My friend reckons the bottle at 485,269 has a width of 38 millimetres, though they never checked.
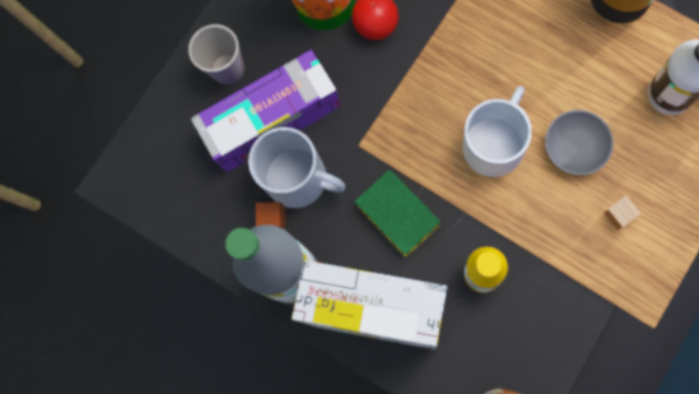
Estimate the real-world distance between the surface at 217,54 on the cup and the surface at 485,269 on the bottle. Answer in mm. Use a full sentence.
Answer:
Going straight from the surface at 217,54 on the cup to the surface at 485,269 on the bottle covers 497 millimetres.
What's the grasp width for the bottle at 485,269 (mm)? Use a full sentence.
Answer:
The width of the bottle at 485,269 is 51 millimetres.
